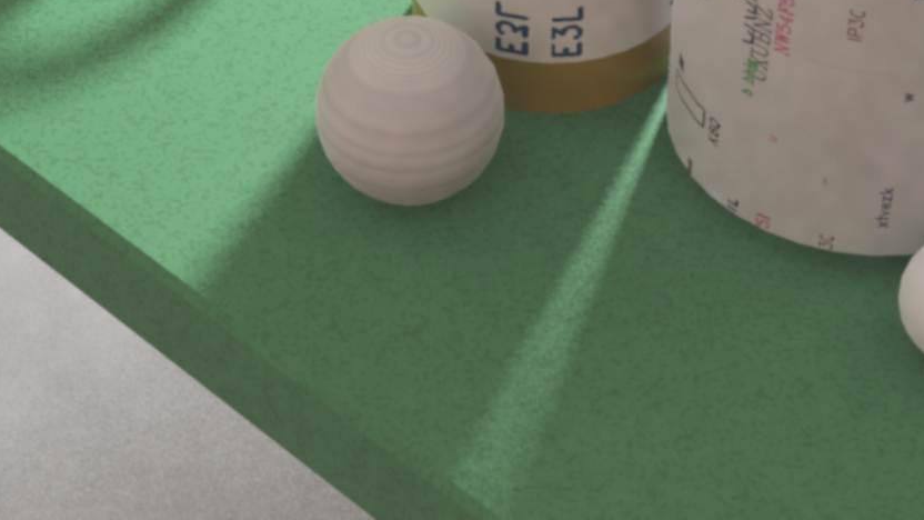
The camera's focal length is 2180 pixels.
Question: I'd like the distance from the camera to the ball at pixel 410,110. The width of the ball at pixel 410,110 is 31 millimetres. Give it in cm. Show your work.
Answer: Real size ≈ 3.1 cm (as stated)
Edge pixels: (315, 110), (503, 110)
Size in pixels = 503 - 315 = 188 px
Distance from the camera = focal length × real size / size in pixels = 2180 × 3.1 / 188 = 35.9 cm
